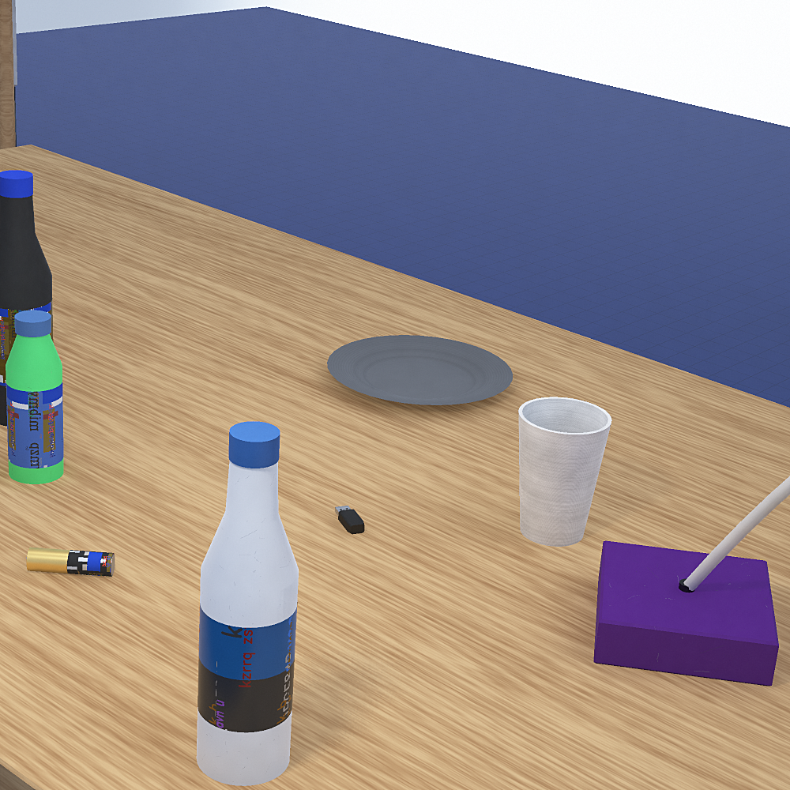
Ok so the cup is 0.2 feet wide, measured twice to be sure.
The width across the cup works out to 0.2 feet.
